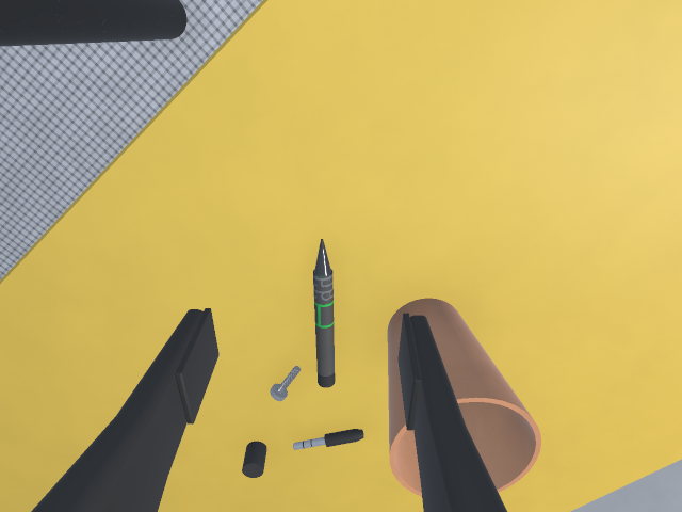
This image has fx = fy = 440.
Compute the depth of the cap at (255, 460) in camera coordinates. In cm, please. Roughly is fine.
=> Approximately 38 cm.
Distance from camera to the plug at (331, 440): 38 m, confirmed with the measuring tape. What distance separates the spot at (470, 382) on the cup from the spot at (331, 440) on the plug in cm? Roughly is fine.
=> I get 19 cm.
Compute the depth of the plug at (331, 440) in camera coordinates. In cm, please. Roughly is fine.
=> 38 m can't be right. It looks like about 38 cm.
